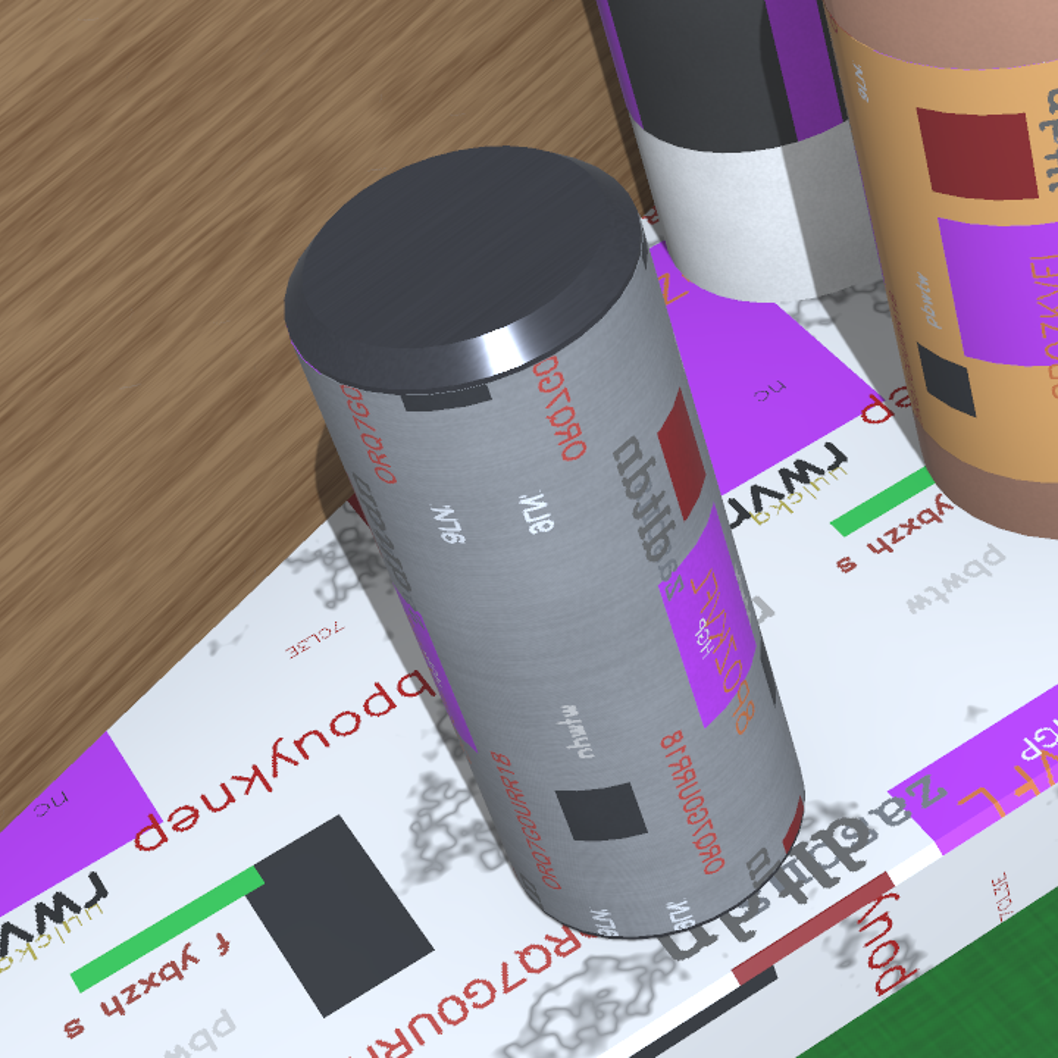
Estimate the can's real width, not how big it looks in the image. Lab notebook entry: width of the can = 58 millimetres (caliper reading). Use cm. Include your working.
Real span = 5.8 cm (as stated)
There's nothing to calculate: the width is 5.8 cm.
